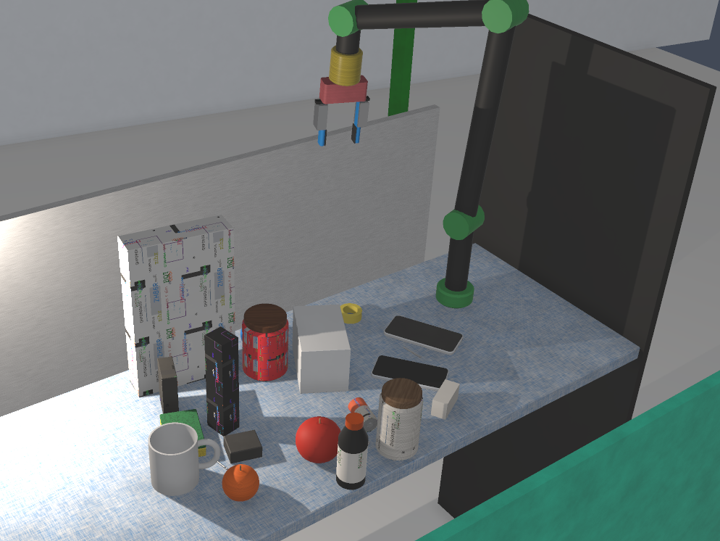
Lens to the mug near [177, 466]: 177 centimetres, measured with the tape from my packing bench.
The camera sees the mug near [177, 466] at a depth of 177 centimetres.
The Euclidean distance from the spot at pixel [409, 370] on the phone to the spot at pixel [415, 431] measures 27 centimetres.
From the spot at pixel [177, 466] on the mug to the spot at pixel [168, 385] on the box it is 21 centimetres.
